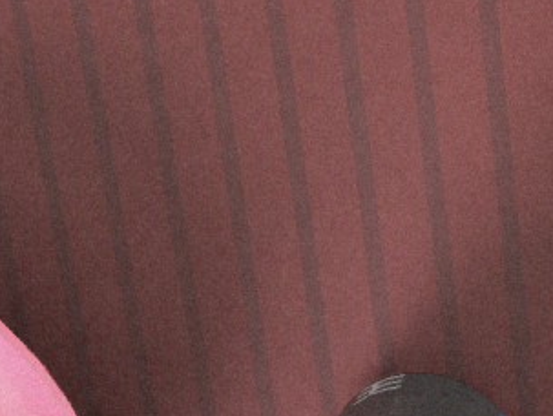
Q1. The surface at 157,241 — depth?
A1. 0.308 m

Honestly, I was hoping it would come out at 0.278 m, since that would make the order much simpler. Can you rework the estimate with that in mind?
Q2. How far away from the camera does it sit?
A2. 0.308 m

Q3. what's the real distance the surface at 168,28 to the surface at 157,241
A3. 0.059 m

